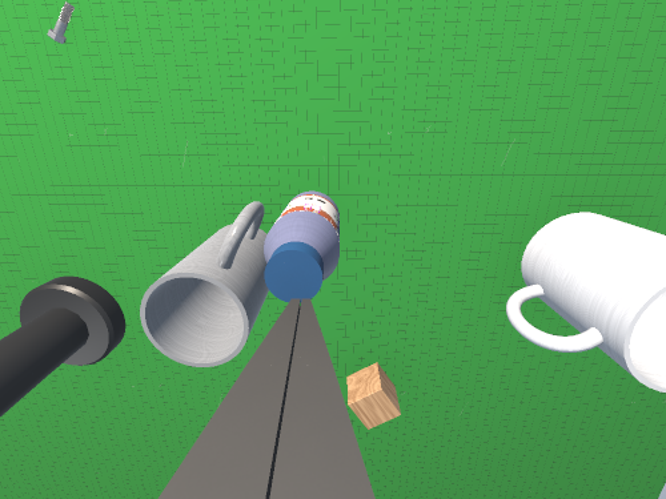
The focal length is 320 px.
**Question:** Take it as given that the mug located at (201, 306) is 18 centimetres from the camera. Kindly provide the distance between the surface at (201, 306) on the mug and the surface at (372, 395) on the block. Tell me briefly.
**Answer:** I get 12.3 centimetres.

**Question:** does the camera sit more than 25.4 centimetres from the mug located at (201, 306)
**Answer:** No.

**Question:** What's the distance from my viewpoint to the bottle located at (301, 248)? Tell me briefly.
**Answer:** That's 11.6 centimetres.

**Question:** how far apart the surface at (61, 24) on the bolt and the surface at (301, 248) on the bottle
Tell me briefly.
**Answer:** 17.9 centimetres

